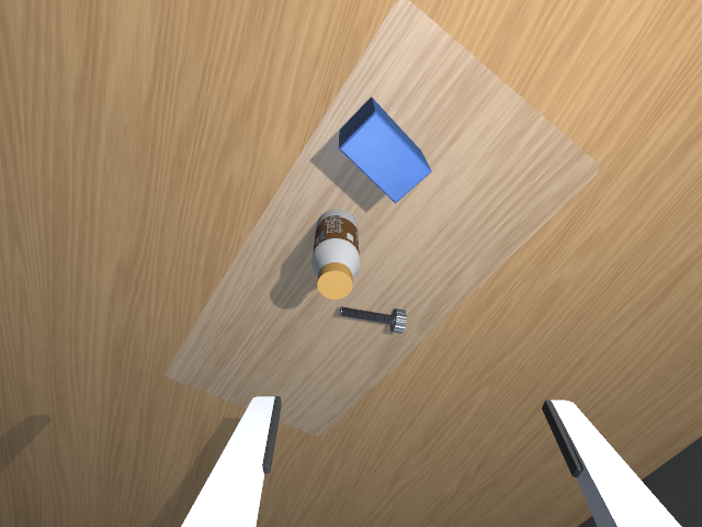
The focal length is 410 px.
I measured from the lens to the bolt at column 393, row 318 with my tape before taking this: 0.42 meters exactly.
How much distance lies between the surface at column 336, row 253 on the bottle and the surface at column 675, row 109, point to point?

About 0.295 meters.

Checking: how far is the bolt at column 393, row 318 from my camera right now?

0.42 meters.

